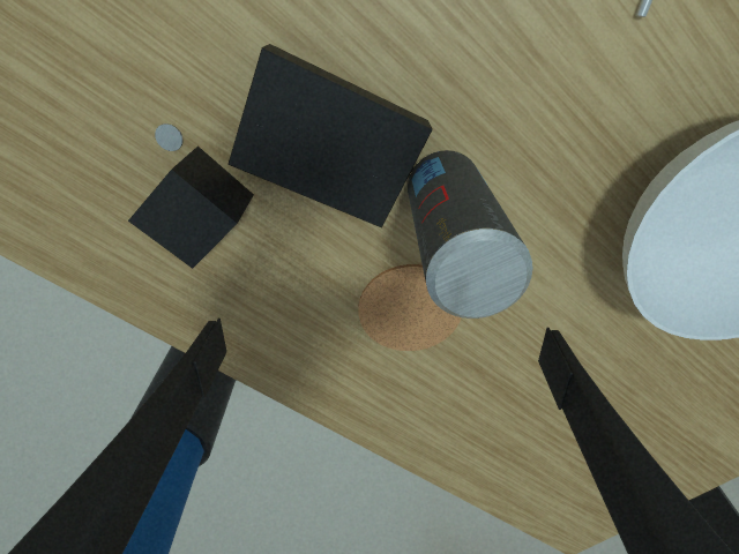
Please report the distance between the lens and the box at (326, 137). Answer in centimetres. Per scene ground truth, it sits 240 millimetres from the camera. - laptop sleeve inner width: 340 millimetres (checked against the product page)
24 cm

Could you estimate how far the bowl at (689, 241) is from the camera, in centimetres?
29.6 cm

